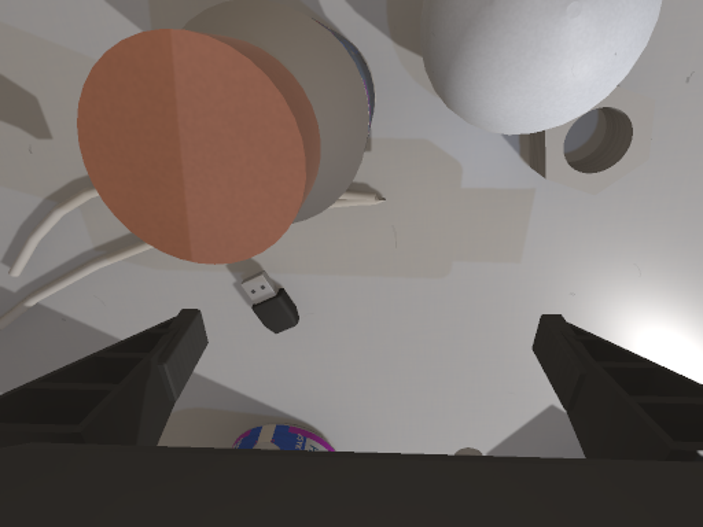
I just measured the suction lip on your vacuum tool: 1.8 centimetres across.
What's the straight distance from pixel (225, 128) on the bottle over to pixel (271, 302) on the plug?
13.3 centimetres

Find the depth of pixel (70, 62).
14.4 centimetres

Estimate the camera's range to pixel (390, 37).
13.2 centimetres

